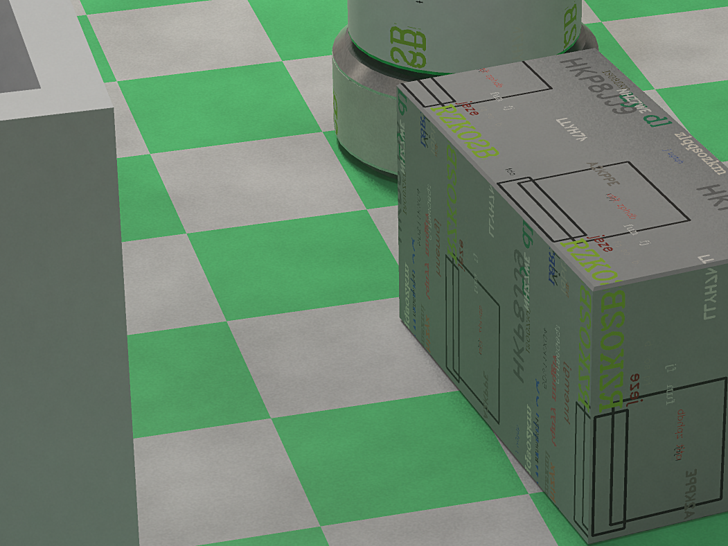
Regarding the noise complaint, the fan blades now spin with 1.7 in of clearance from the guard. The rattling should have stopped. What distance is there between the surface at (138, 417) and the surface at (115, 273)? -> Approx. 8.1 in.
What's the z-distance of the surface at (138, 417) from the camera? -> Approx. 35.6 in.
